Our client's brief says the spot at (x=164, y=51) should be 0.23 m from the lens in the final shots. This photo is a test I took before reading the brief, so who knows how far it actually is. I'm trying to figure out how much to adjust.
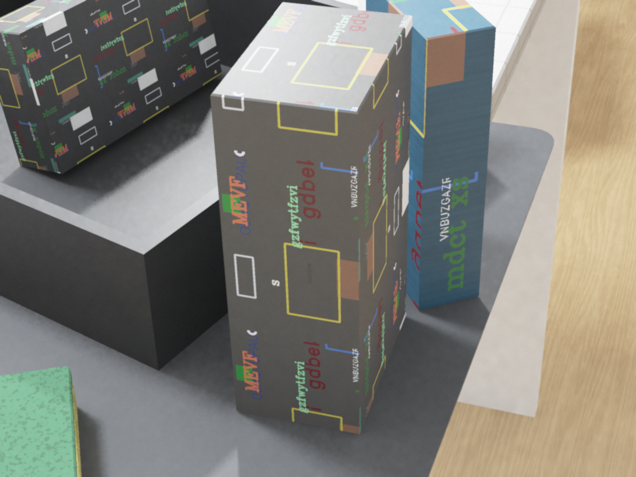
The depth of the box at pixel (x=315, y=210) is 0.53 m.
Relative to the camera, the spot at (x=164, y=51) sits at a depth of 0.85 m.
